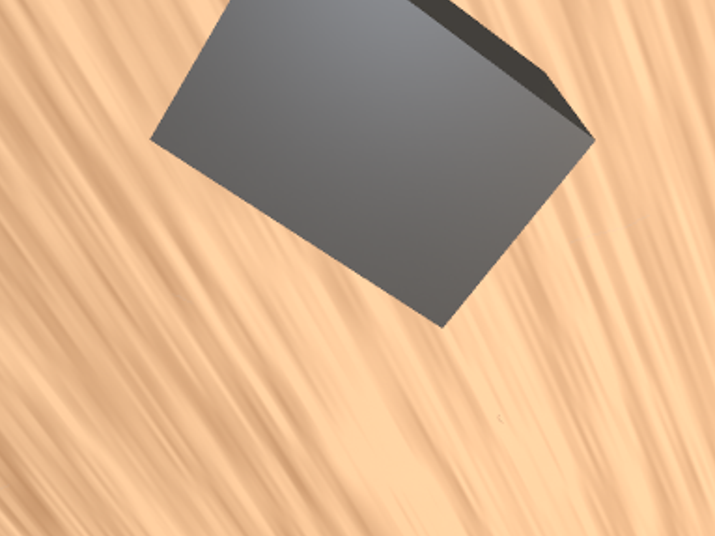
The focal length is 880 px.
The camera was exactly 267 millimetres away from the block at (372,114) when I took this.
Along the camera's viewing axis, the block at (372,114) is 267 millimetres out.
